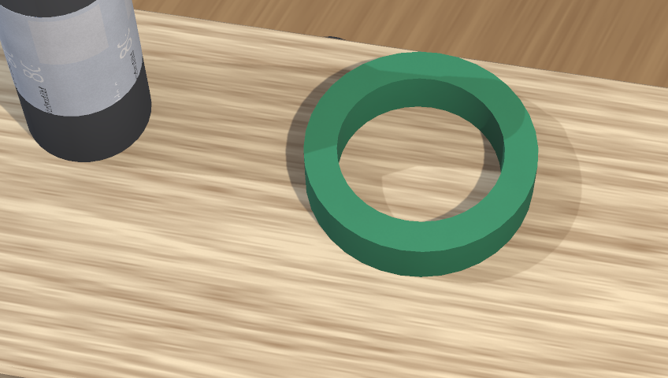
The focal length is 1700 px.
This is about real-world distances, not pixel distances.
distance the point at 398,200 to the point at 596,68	382 millimeters
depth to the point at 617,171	787 millimeters
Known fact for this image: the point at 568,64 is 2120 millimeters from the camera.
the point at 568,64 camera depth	2120 millimeters
